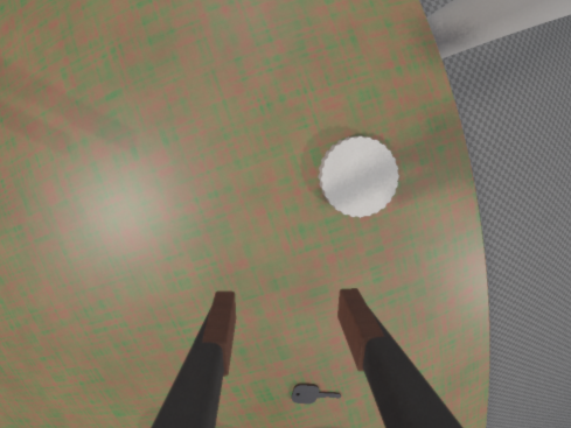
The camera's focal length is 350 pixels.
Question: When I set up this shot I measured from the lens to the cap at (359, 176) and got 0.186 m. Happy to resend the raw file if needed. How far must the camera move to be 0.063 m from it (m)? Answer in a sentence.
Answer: It works out to 0.123 m.

